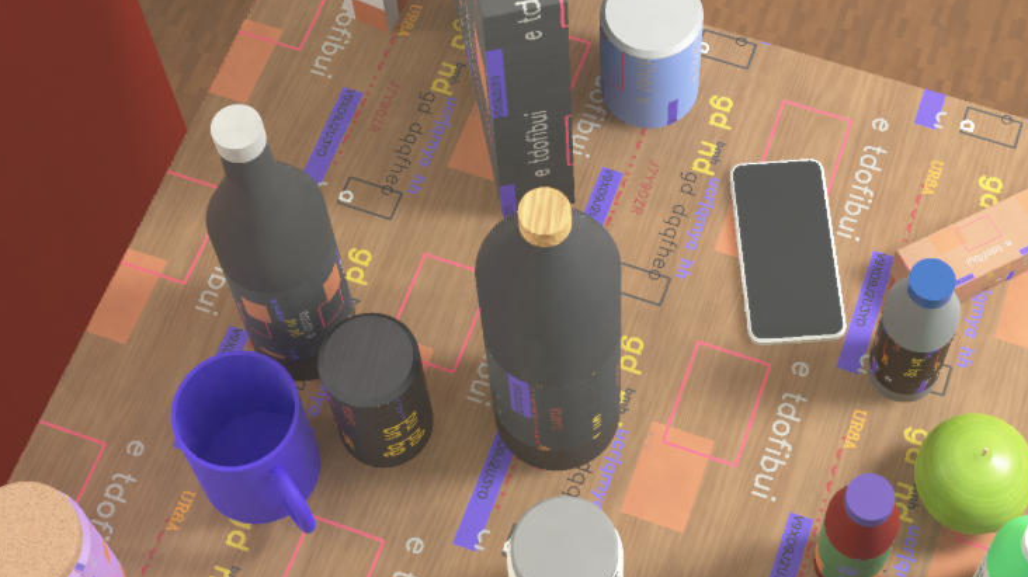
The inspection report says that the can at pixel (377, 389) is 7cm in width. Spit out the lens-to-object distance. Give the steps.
Physical size = 7.0 cm (your figure)
Endpoints: (329, 402), (424, 378)
Size in the image = √((424 − 329)² + (402 − 378)²) = 98 px
Focal length ≈ 2020 px
Distance from the camera = focal length × physical size ÷ size in the image = 2020 × 7.0 ÷ 98 = 144.3 cm
